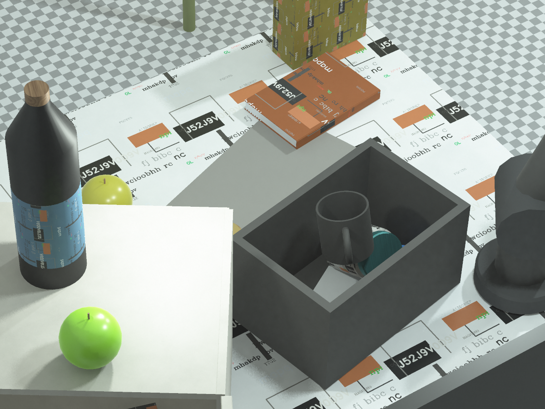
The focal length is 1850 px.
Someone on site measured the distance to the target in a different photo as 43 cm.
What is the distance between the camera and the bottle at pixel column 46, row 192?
228 cm from the camera.
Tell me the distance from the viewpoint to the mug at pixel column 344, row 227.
265 cm.
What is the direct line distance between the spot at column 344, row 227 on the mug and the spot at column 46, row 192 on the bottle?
Roughly 54 cm in a straight line.
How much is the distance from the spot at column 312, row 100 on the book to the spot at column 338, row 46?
It's about 16 cm.
